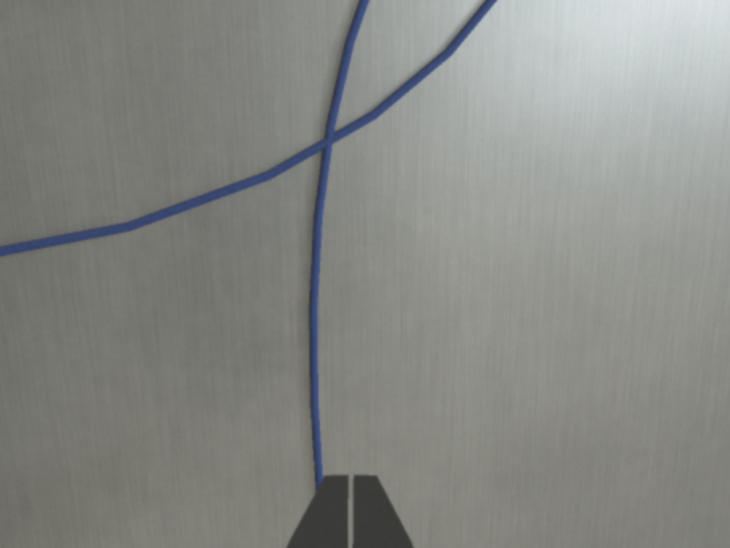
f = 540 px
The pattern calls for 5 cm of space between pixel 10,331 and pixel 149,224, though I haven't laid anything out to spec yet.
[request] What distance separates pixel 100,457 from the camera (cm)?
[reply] 18.8 cm.
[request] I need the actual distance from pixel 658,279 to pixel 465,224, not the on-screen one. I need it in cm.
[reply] 8.2 cm.
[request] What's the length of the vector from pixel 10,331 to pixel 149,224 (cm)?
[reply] 5.6 cm.
